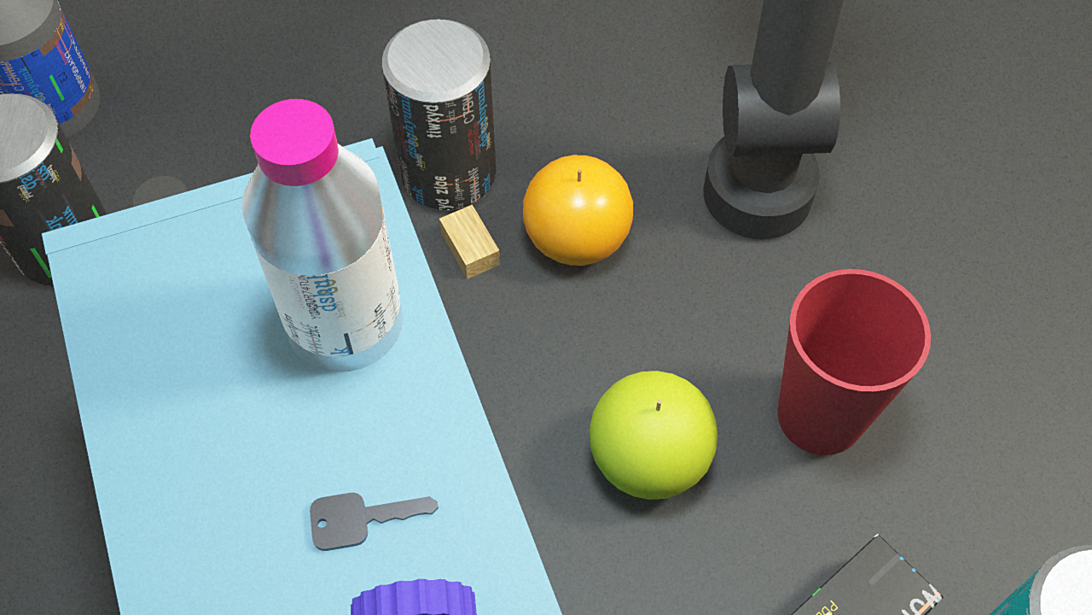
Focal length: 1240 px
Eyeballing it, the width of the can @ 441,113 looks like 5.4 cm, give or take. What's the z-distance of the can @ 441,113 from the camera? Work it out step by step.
Actual span ~ 6.3 cm
Edges: (391, 118), (492, 112)
Apparent span = sqrt((492 - 391)**2 + (118 - 112)**2) = 101 px
Distance from the camera = focal length * actual span / apparent span = 1240 * 6.3 / 101 = 77.3 cm
